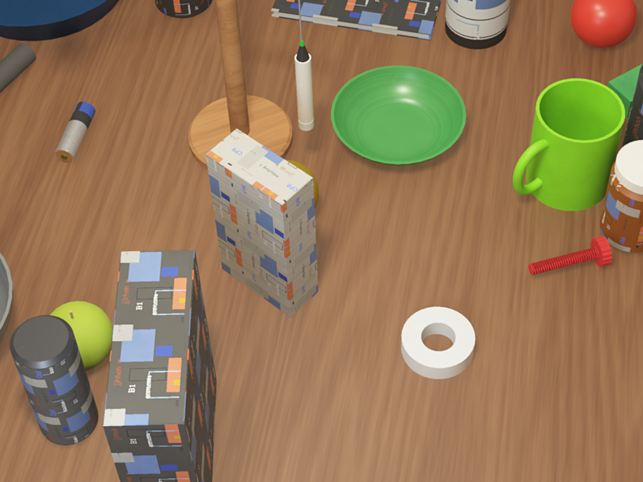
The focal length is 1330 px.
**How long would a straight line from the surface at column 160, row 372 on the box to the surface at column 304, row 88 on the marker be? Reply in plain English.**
37.7 cm

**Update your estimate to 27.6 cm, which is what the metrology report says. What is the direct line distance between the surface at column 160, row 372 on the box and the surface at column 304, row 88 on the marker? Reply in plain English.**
I get 27.6 cm.

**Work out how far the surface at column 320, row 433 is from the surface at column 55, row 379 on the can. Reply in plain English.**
17.8 cm

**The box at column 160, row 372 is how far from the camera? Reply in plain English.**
The depth is 72.4 cm.

